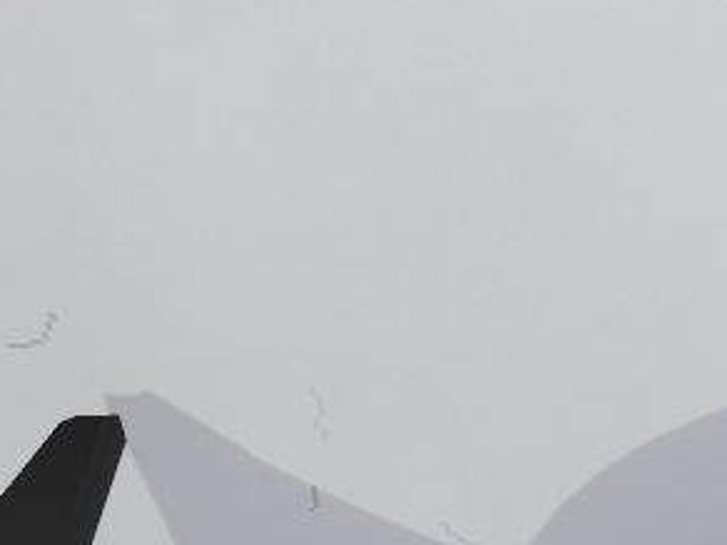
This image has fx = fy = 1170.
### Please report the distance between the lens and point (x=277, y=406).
0.131m

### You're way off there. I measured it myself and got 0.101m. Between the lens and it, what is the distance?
0.101m

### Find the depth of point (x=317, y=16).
0.075m

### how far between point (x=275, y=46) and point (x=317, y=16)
0.004m

